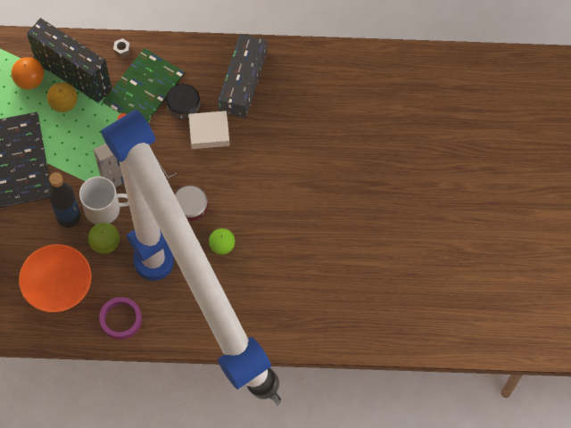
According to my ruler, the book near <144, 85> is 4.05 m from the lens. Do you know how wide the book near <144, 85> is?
roughly 0.14 m

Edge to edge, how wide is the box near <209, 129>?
roughly 0.11 m

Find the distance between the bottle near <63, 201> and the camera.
roughly 3.74 m

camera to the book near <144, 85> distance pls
4.05 m

